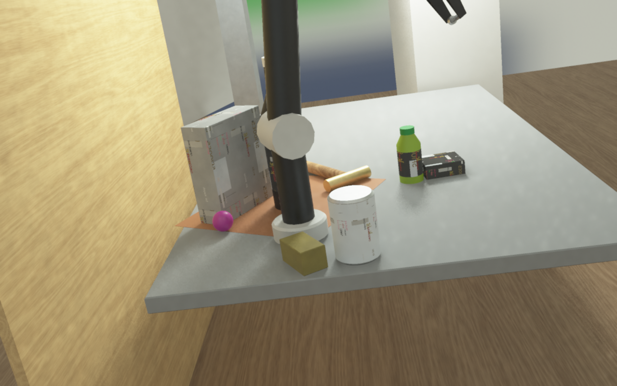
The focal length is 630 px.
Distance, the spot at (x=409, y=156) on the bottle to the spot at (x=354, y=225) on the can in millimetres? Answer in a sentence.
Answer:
The straight-line distance between the spot at (x=409, y=156) on the bottle and the spot at (x=354, y=225) on the can is 372 mm.
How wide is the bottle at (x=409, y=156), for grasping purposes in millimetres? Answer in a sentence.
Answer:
The bottle at (x=409, y=156) has a width of 50 mm.
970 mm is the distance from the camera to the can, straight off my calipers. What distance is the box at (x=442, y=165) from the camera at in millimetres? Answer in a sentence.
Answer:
In camera coordinates, the box at (x=442, y=165) has a depth of 1315 mm.
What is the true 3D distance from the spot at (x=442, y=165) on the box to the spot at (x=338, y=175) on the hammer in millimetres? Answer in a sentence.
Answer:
Measured in 3D, the distance from the spot at (x=442, y=165) on the box to the spot at (x=338, y=175) on the hammer is 218 mm.
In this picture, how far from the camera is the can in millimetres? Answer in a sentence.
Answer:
The range from the camera to the can is 970 mm.
